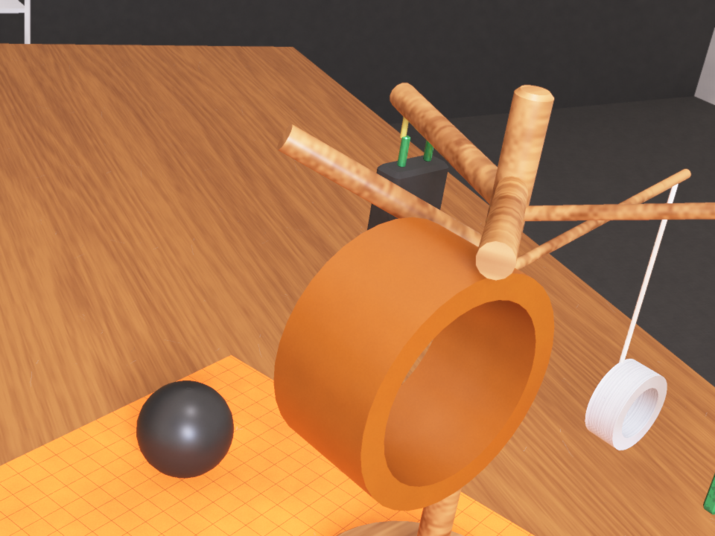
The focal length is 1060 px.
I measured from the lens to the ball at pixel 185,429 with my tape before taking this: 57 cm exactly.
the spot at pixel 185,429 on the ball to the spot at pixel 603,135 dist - 304.9 cm.
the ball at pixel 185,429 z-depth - 57 cm.
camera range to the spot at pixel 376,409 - 33 cm.
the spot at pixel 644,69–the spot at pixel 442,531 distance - 354.5 cm.
